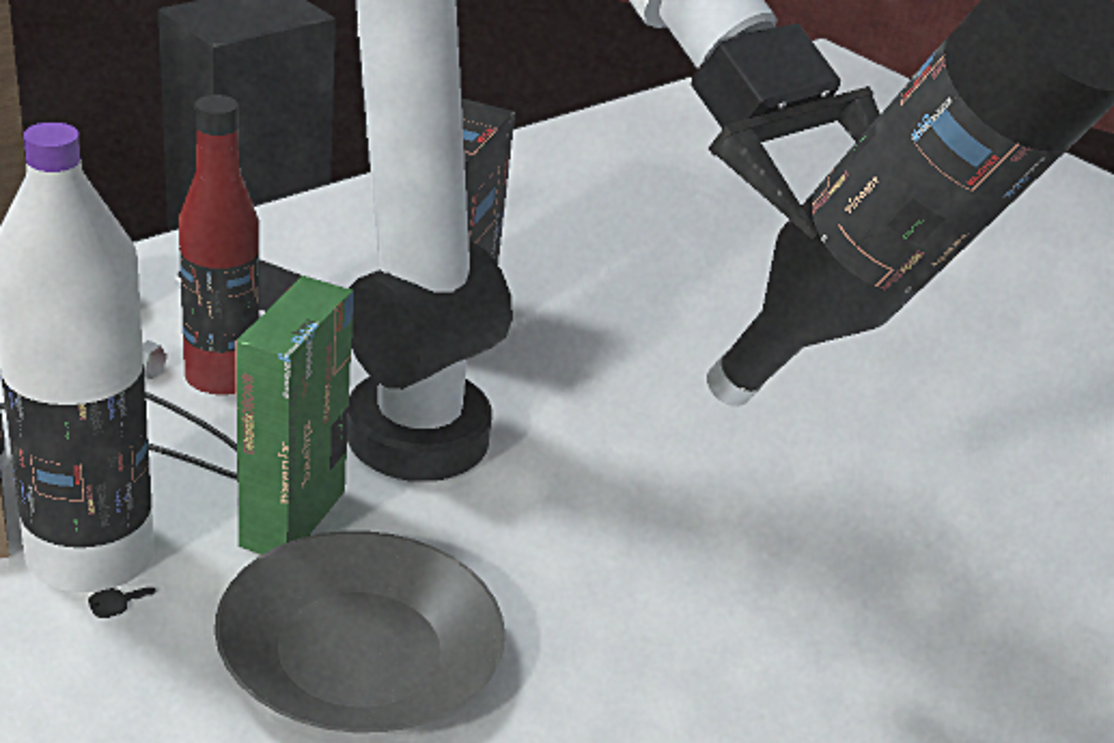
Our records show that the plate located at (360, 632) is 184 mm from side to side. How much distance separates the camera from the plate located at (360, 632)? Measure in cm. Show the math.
Real size ≈ 18.4 cm (given)
Edge pixels: (216, 632), (503, 632)
Size in the image = 503 - 216 = 287 px
Focal length ≈ 1550 px
Distance from the camera = focal length * real size / size in the image = 1550 * 18.4 / 287 = 99.4 cm
